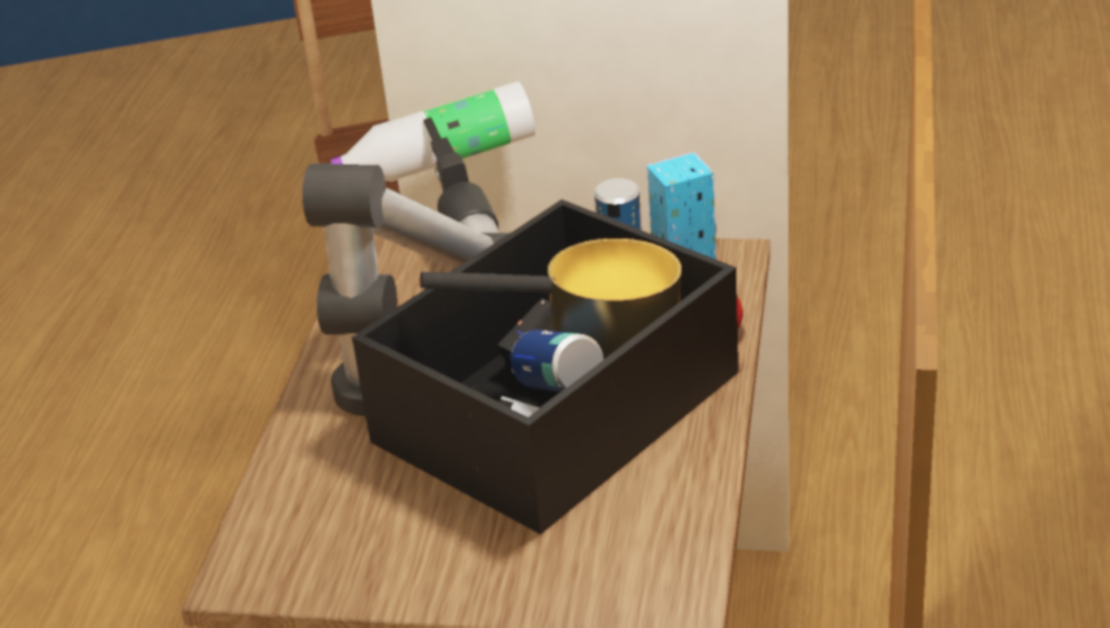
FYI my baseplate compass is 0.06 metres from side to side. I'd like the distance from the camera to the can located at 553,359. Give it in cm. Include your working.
Actual size ≈ 7.1 cm
Edges: (553, 389), (559, 332)
Size in the image = sqrt((559 - 553)^2 + (389 - 332)^2) = 57 px
Focal length ≈ 1780 px
Depth = focal length * actual size / size in the image = 1780 * 7.1 / 57 = 221.7 cm
